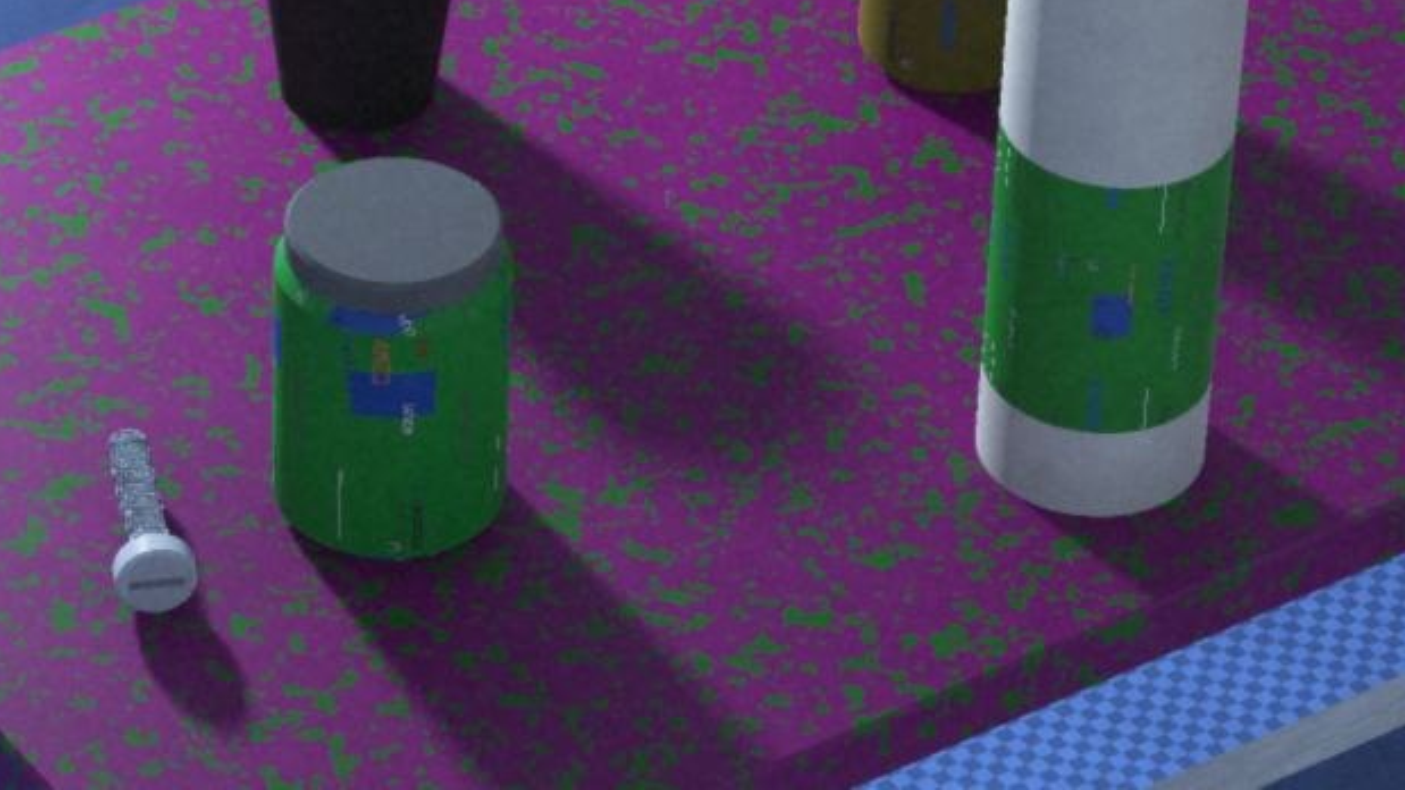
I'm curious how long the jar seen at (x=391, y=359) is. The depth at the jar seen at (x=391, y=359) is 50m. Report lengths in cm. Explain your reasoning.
50m can't be right, so I'll go by the picture.
Distance ≈ 299.0 cm
Edges: (385, 559), (397, 158)
Size in the image = √((397 − 385)² + (559 − 158)²) = 401 px
Focal length ≈ 8020 px
Physical size = distance × size in the image / focal length = 299.0 × 401 / 8020 = 14.9 cm
